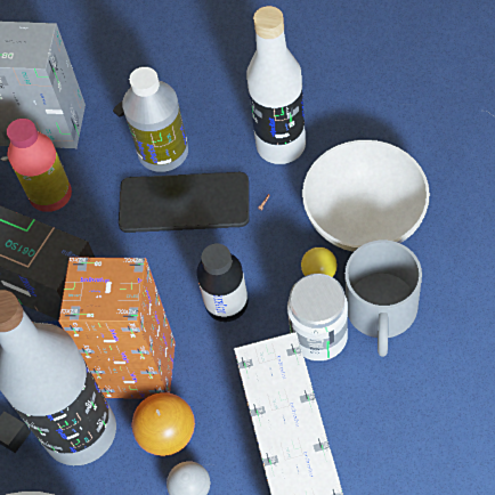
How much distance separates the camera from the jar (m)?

The jar sits 1.098 metres from the camera.

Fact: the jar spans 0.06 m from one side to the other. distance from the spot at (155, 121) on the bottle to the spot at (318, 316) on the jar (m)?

As the crow flies, the spot at (155, 121) on the bottle to the spot at (318, 316) on the jar is 0.301 metres.

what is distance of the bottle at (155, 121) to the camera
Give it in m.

Seen from the camera, the bottle at (155, 121) lies at a depth of 1.215 metres.

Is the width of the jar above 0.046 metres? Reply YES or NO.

YES

